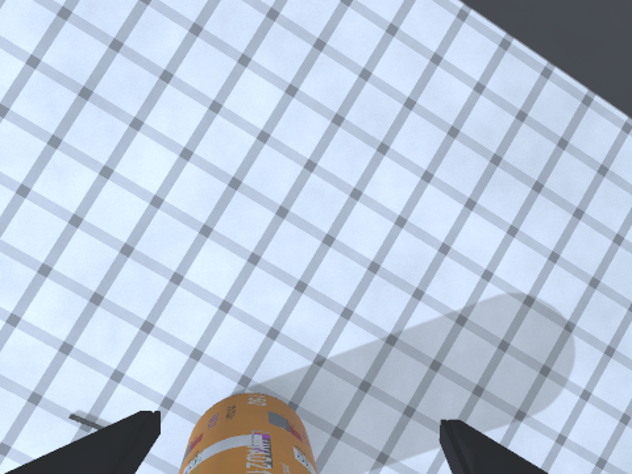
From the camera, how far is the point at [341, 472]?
about 319 mm
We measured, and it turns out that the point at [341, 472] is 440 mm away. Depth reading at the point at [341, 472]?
440 mm
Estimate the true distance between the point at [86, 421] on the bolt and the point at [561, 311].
about 377 mm
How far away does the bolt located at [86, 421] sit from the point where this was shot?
about 414 mm
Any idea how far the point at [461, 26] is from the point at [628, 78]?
about 682 mm
